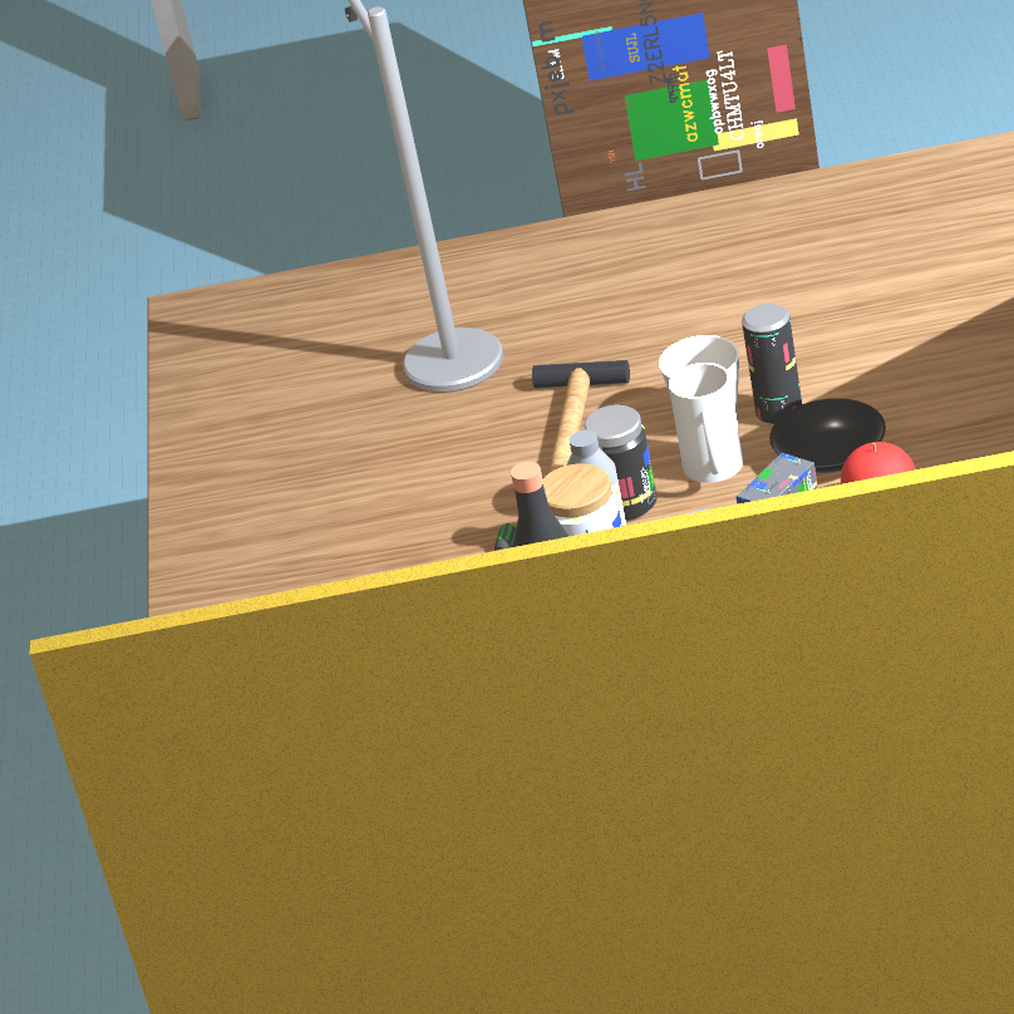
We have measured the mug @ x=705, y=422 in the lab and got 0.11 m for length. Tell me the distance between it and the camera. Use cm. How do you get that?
Actual span = 11.0 cm (your figure)
Edge pixels: (696, 364), (716, 481)
Span in pixels = √((716 - 696)² + (481 - 364)²) = 119 px
Focal length ≈ 3250 px
Depth = focal length · actual span / span in pixels = 3250 · 11.0 / 119 = 300.4 cm
